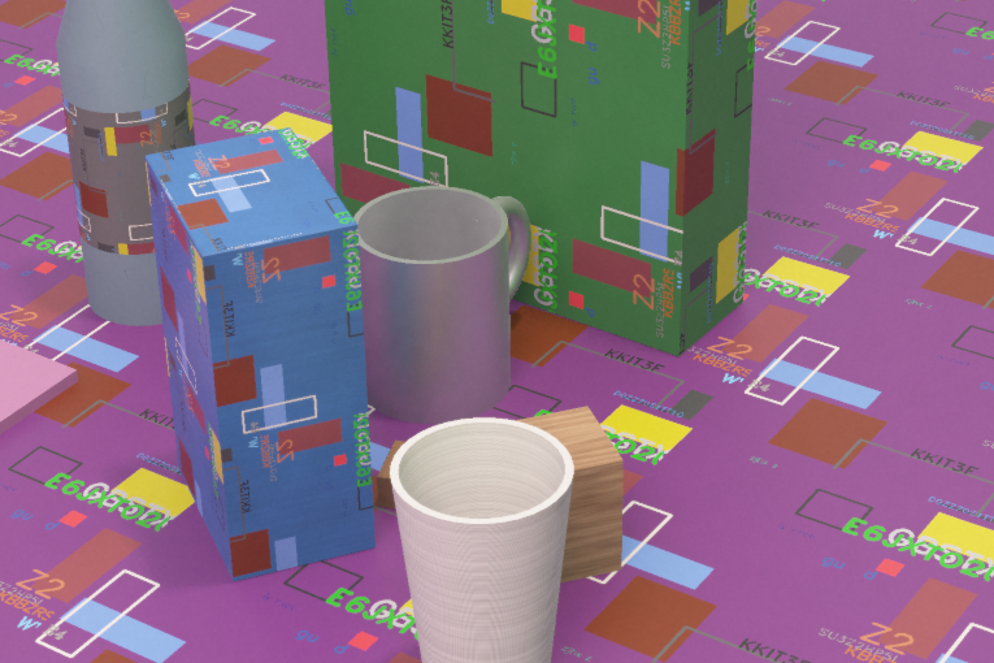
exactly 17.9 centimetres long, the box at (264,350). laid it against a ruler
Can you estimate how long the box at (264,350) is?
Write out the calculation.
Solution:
Physical size = 17.9 cm (from the question)
No estimate is needed, so the answer is 17.9 cm.
